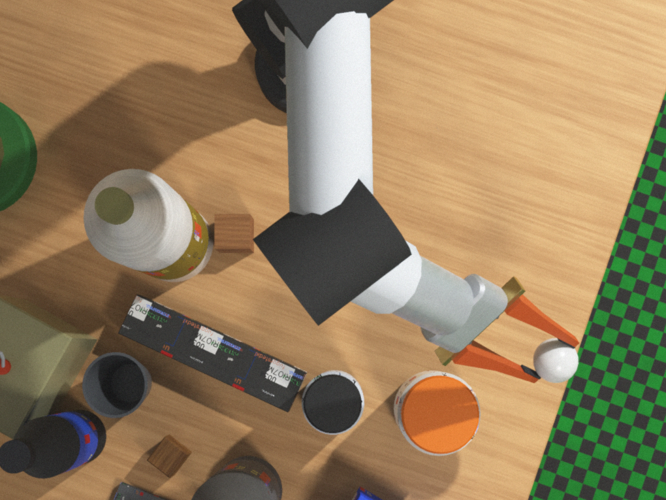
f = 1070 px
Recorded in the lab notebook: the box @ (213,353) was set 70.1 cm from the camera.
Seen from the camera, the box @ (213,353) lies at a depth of 70.1 cm.
